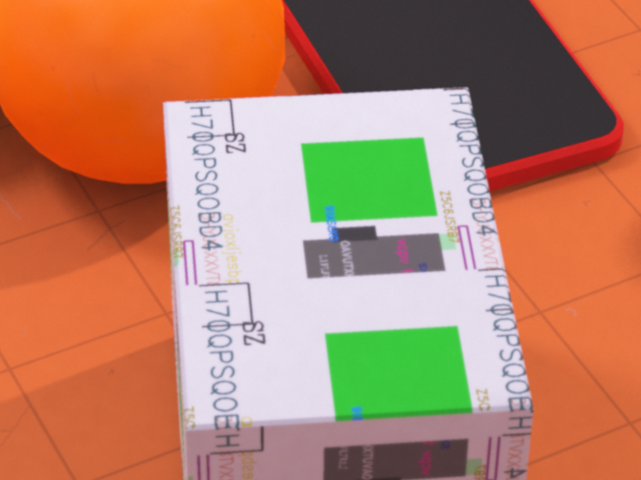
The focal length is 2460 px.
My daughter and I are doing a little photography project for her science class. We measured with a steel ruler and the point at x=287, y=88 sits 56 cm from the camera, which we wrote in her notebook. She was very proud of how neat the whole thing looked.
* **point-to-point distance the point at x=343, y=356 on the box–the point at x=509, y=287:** 10.9 cm.
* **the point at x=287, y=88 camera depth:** 56 cm.
